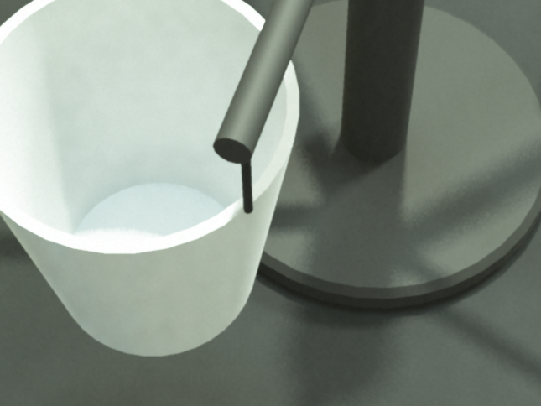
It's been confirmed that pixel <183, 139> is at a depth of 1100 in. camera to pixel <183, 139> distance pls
1100 in can't be right. It looks like about 16.8 in.
